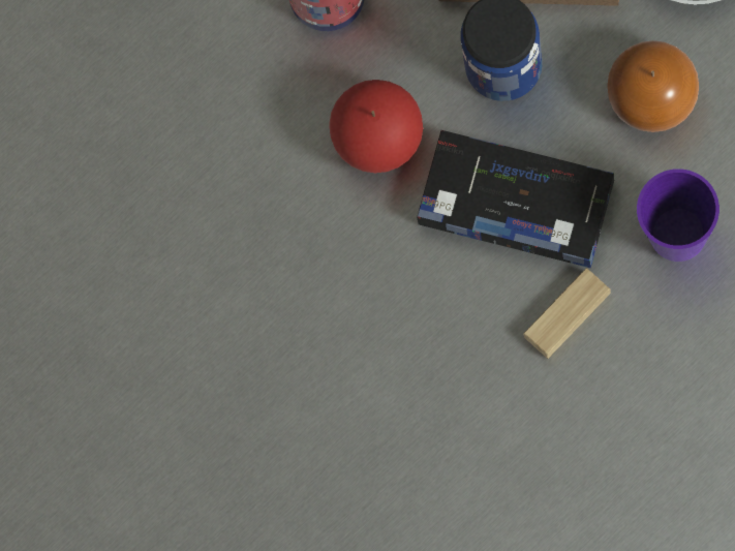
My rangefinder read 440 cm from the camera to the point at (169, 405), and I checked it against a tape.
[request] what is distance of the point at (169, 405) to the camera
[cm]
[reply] 440 cm
